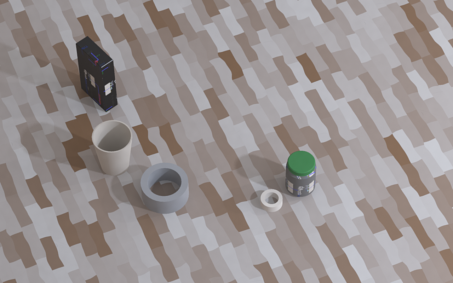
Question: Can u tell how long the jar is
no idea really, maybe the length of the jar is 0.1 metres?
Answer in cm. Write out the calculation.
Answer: Depth ~ 363.8 cm
Endpoints: (299, 196), (302, 150)
Apparent size = sqrt((302 - 299)**2 + (196 - 150)**2) = 46 px
Focal length ~ 1640 px
Real size = depth * apparent size / focal length = 363.8 * 46 / 1640 = 10.2 cm
